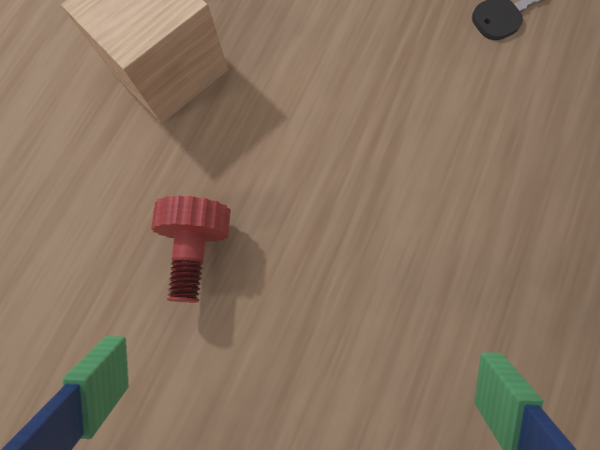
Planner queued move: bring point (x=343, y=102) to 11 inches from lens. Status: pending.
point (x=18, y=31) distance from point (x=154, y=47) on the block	5 inches.
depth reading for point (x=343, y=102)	10 inches.
